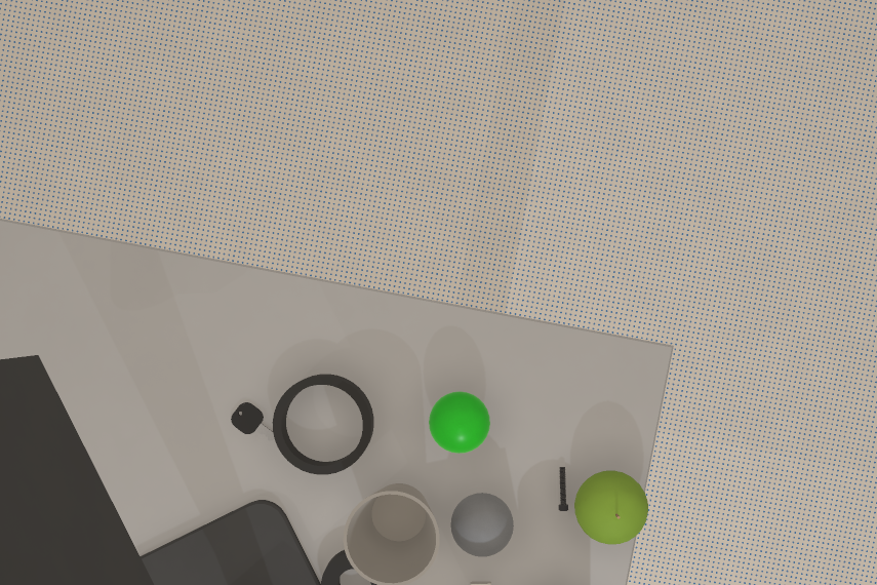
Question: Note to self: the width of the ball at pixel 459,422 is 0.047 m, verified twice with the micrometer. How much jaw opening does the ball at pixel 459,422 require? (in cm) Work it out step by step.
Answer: Physical size ≈ 4.7 cm, as given
So the width is 4.7 cm.
